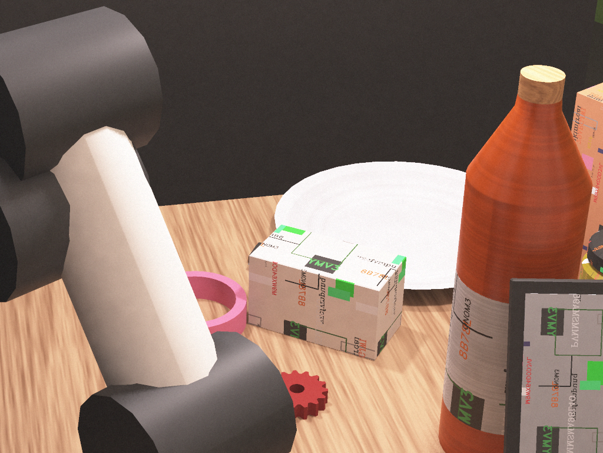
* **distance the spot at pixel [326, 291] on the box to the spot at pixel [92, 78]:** 46 centimeters.
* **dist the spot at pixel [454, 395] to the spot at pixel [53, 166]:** 41.5 centimeters.
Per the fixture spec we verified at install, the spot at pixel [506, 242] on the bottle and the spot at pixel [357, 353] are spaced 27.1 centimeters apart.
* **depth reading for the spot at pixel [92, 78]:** 65.9 centimeters.
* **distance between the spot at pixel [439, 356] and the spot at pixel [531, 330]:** 27.4 centimeters.
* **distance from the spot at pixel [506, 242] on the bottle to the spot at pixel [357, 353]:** 27.1 centimeters.
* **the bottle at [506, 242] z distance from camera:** 87.5 centimeters.
